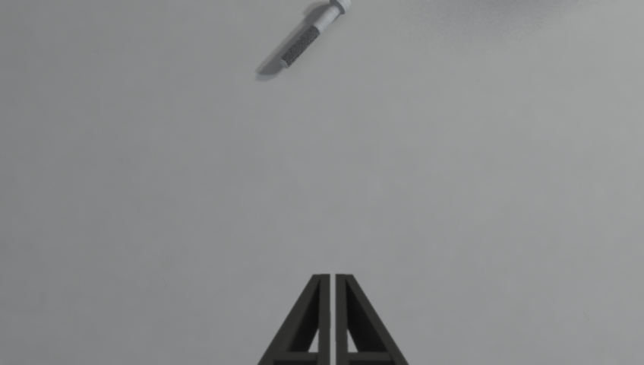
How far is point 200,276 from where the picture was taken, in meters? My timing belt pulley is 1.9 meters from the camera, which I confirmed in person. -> Depth: 0.249 meters.
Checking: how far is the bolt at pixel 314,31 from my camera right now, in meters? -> Close to 0.27 meters.
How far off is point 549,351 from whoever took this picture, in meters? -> Roughly 0.243 meters from the viewpoint.
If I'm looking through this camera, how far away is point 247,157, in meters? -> Looks like 0.262 meters.
